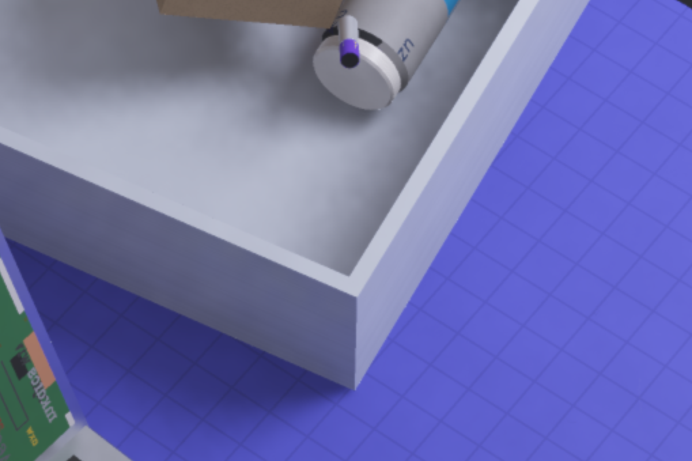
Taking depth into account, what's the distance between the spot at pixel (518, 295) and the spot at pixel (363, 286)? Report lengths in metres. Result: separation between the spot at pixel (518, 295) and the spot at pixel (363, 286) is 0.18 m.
0.18 m.
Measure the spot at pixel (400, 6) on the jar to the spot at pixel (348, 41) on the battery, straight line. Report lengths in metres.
0.07 m.
